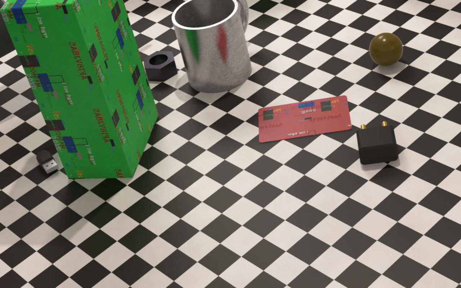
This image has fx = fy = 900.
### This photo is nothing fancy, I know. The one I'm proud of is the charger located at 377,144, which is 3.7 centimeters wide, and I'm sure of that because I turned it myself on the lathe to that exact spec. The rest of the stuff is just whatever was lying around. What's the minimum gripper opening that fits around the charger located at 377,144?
No need to estimate: it's 3.7 centimeters.

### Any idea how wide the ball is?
3.7 centimeters

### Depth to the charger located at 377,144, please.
The camera is 88.5 centimeters from the charger located at 377,144.

